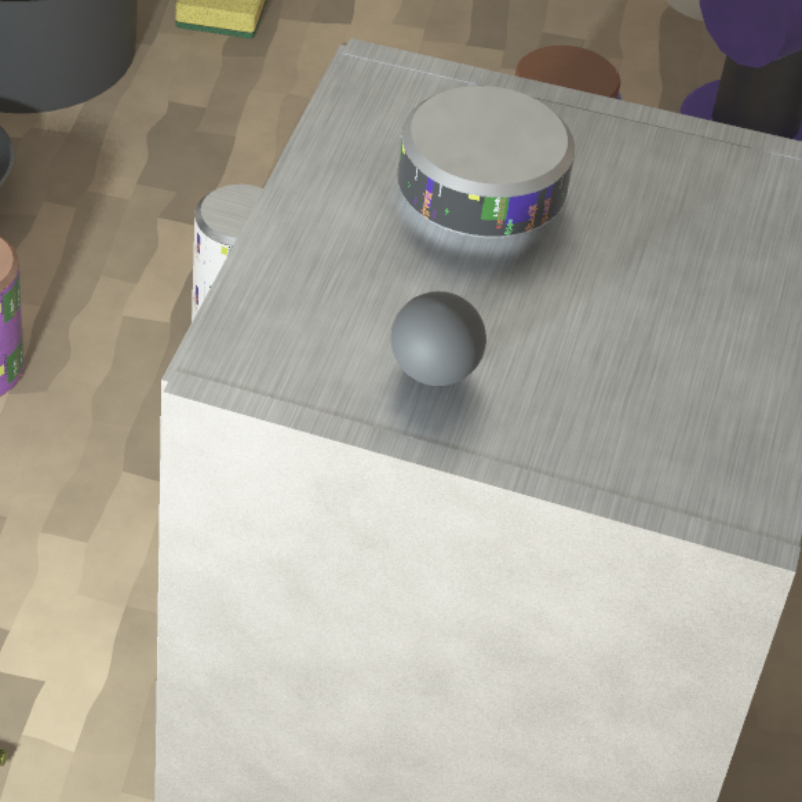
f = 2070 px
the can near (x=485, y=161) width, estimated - 0.082 m.
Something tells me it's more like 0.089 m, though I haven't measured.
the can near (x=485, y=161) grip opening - 0.082 m.
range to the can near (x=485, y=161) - 1.007 m.
